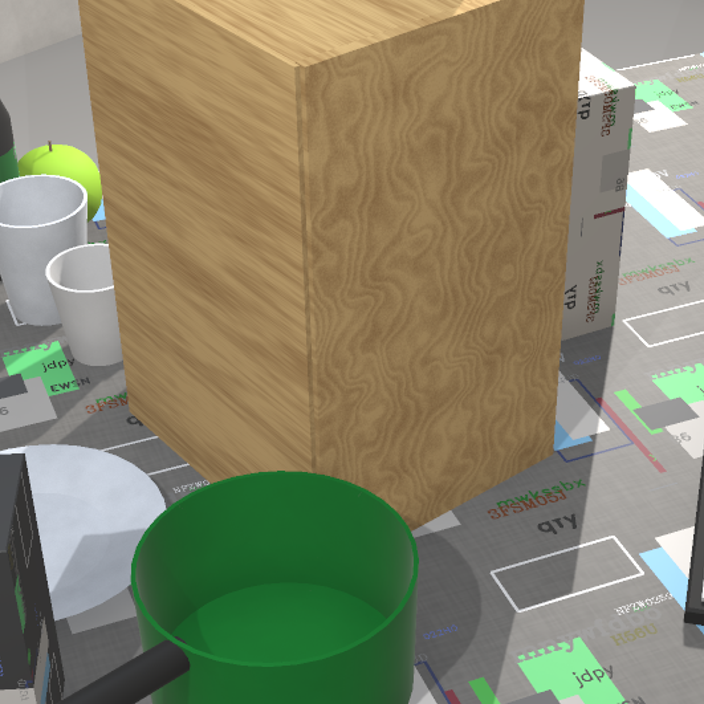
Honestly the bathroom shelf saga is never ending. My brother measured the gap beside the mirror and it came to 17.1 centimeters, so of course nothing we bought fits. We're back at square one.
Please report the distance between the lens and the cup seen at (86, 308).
123.9 centimeters.
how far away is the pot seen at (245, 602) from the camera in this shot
105 centimeters.
